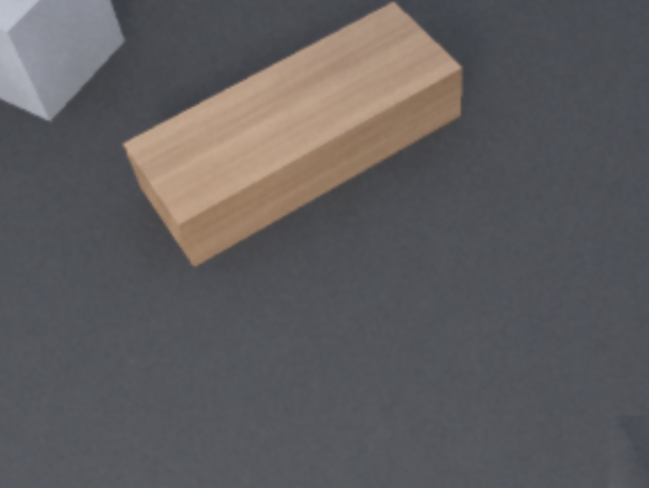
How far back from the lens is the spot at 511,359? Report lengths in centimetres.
~35 cm
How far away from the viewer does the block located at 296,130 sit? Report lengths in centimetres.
~37 cm
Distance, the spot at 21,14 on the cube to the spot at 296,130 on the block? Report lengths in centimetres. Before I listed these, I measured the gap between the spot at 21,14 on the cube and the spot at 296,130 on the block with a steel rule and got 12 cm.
12 cm
